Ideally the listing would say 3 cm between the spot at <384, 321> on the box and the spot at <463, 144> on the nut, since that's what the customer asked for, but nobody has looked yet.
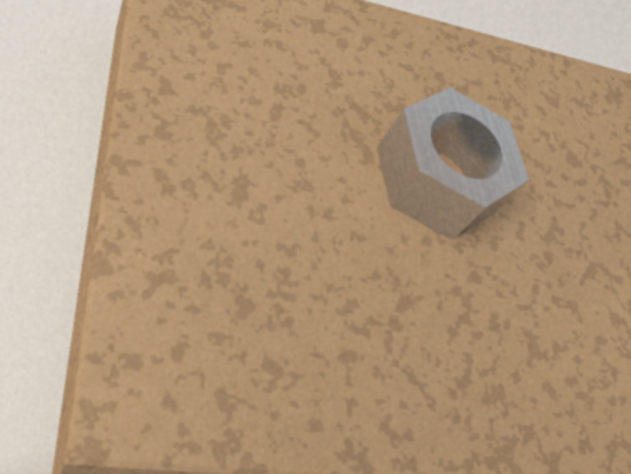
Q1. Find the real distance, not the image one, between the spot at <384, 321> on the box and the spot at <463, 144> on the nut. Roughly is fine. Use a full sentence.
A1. Measured point to point, the spot at <384, 321> on the box and the spot at <463, 144> on the nut are 5 cm apart.

